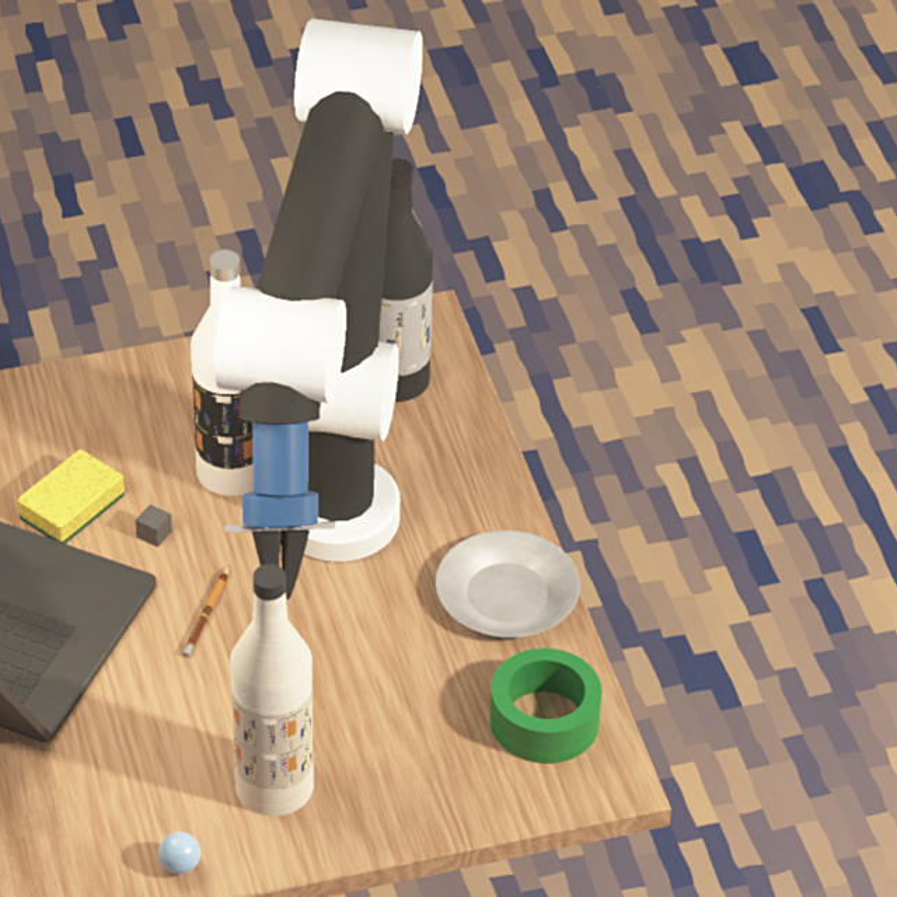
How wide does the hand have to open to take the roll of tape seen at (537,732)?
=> 0.3 ft
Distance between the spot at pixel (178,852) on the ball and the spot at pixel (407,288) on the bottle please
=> Just about 2.3 ft.
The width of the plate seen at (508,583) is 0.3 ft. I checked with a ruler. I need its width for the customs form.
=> 0.3 ft wide.
